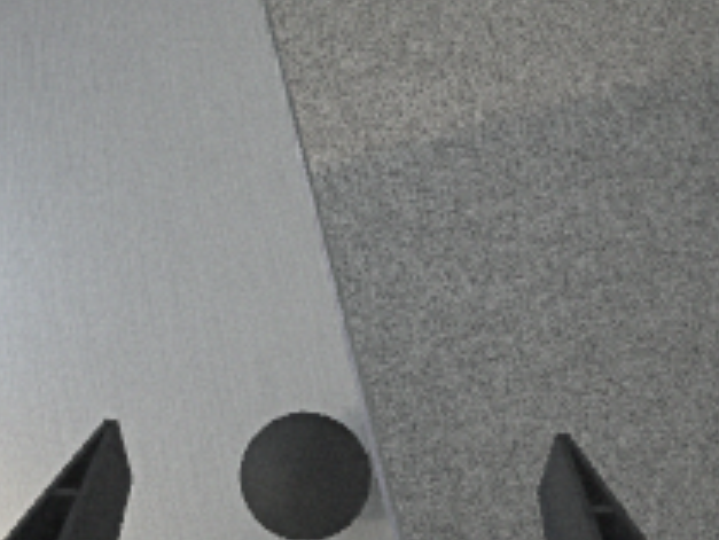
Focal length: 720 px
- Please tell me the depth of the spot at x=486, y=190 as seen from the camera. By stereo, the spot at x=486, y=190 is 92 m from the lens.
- That 92 m doesn't fit this picture. I'd estimate 1.233 m.
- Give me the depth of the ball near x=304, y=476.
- About 0.19 m.
